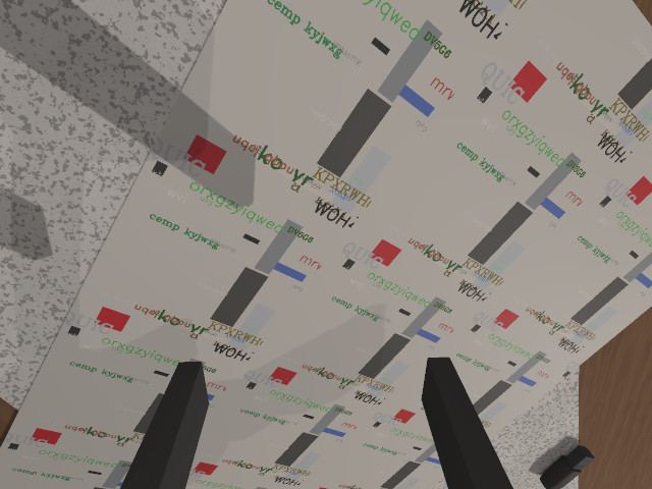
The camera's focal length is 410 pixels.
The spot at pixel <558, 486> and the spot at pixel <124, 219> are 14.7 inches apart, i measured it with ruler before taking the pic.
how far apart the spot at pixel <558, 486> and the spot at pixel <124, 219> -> 14.7 inches
